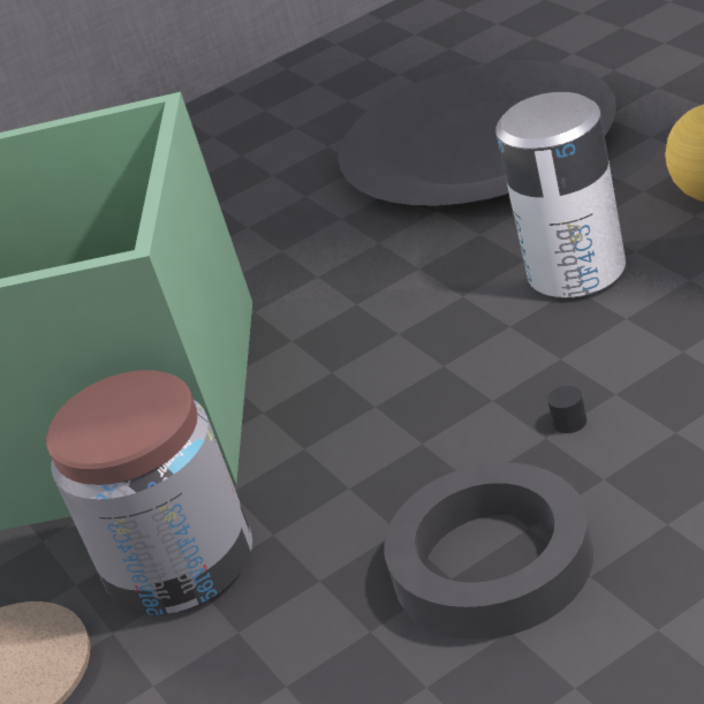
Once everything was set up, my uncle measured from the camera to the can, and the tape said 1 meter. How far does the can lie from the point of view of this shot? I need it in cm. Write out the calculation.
Distance from the camera = 100.0 cm (your figure)
Answer: 100.0 cm
